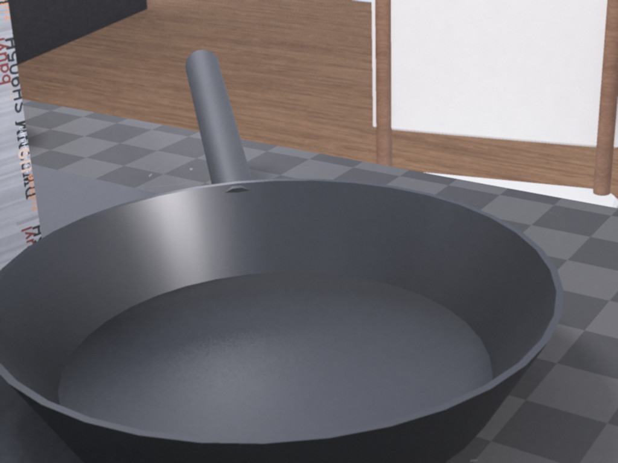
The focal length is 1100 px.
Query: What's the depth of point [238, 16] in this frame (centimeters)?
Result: 533.4 centimeters
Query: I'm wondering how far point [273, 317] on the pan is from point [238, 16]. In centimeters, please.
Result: 494.9 centimeters
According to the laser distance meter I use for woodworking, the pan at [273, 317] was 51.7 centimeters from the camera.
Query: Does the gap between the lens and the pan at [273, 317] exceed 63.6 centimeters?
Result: no
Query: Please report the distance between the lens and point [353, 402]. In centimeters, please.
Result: 44.7 centimeters
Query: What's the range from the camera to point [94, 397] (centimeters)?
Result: 45.7 centimeters
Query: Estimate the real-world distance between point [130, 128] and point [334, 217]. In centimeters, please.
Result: 29.4 centimeters
